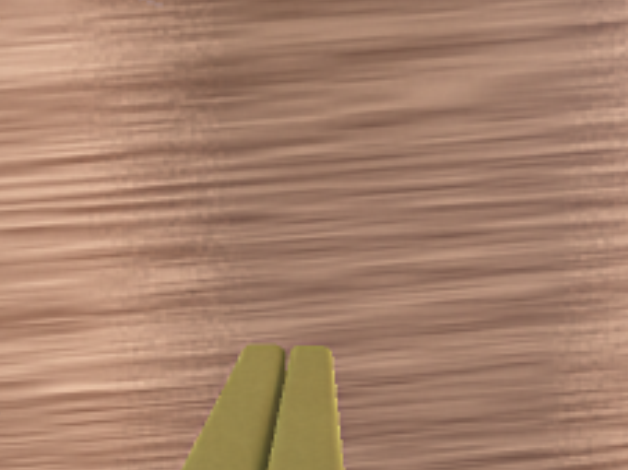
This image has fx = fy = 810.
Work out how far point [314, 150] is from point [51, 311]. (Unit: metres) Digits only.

0.066

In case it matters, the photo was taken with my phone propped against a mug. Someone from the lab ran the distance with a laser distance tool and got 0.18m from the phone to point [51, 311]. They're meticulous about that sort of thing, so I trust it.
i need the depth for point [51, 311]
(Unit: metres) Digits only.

0.18

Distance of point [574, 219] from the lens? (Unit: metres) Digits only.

0.165

